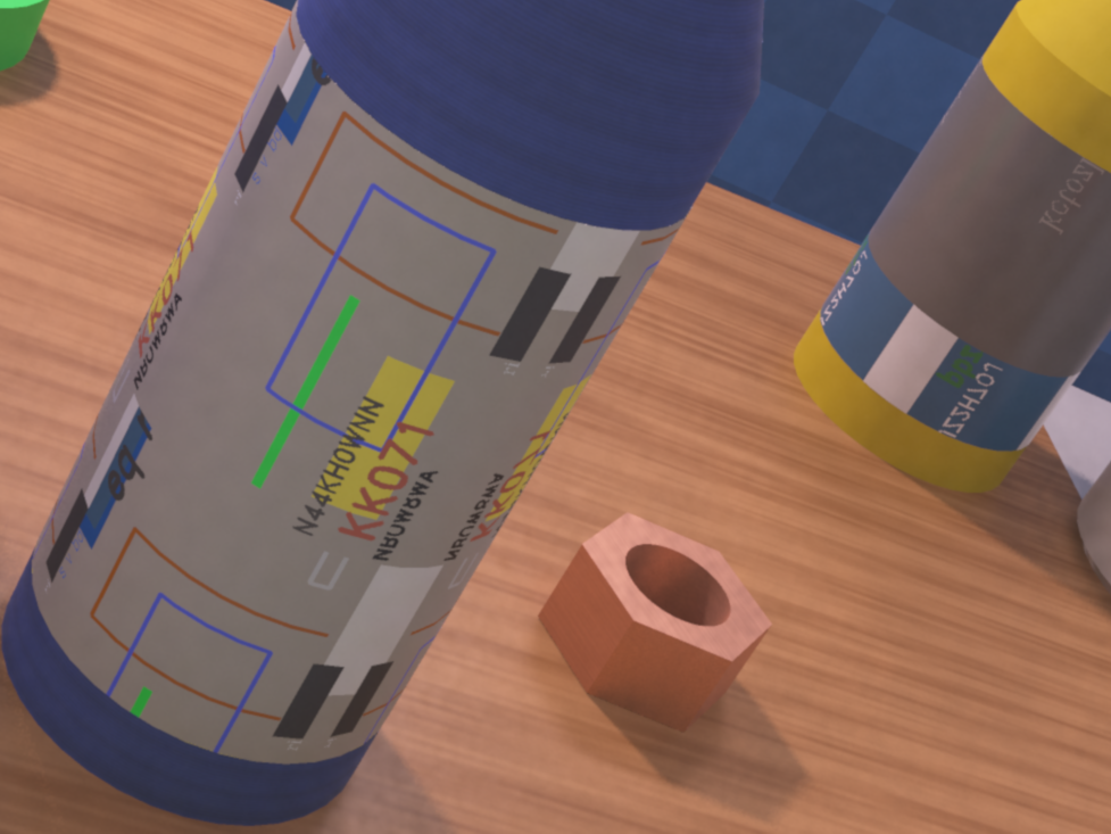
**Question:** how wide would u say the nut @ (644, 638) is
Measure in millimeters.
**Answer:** around 40 millimeters

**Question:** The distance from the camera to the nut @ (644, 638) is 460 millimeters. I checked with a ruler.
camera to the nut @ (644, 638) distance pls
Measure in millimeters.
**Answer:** 460 millimeters

